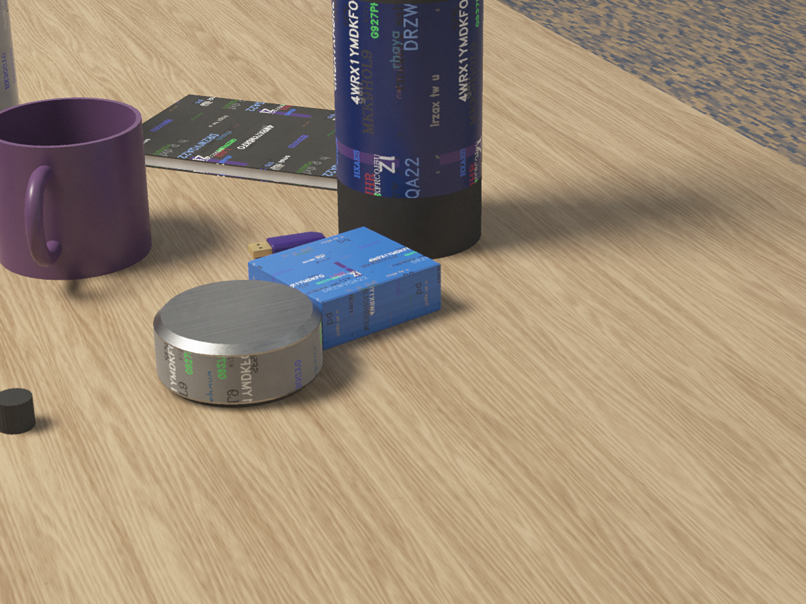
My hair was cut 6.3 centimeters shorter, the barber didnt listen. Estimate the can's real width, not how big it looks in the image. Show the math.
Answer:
Distance: about 83.3 cm
Edge pixels: (154, 347), (321, 340)
Apparent size = sqrt((321 - 154)^2 + (347 - 340)^2) = 167 px
Focal length: about 1670 px
Physical size = distance * apparent size / focal length = 83.3 * 167 / 1670 = 8.3 cm
